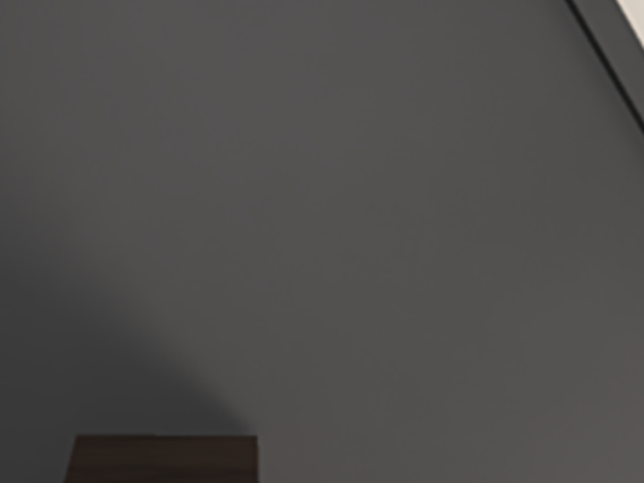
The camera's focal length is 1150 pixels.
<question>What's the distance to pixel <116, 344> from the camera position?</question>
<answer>It's roughly 25.9cm from the lens.</answer>
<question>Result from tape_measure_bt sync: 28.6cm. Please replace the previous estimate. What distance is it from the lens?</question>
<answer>It's 28.6cm away.</answer>
